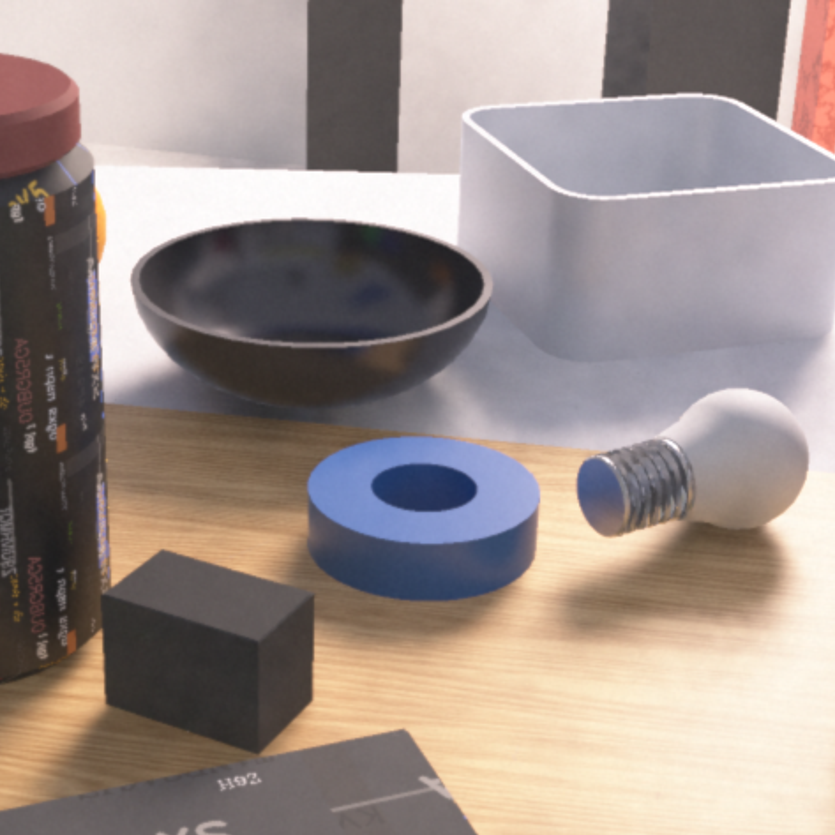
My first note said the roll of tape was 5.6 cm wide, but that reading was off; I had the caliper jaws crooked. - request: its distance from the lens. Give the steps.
Physical size ≈ 6.7 cm
Endpoints: (308, 519), (537, 519)
Apparent size = 537 - 308 = 229 px
Focal length ≈ 1880 px
Depth = focal length * physical size / apparent size = 1880 * 6.7 / 229 = 55.0 cm
